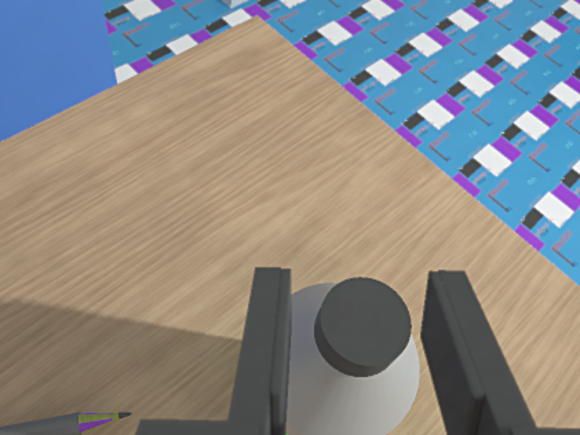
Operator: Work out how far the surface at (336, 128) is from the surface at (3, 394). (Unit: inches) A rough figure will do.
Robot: About 10 in.
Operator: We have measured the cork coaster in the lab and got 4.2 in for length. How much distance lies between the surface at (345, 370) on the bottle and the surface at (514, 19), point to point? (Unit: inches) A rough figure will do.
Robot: About 69 in.
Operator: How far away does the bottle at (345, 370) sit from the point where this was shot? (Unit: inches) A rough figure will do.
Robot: About 7 in.
